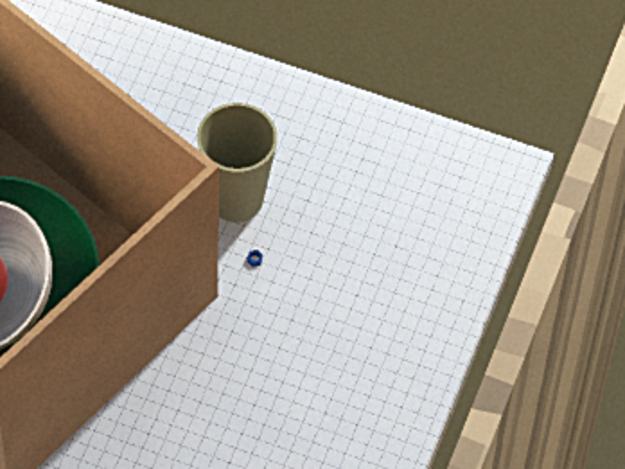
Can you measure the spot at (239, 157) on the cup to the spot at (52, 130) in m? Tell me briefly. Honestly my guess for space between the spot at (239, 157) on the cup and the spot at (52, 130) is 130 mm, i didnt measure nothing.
Roughly 0.17 m.
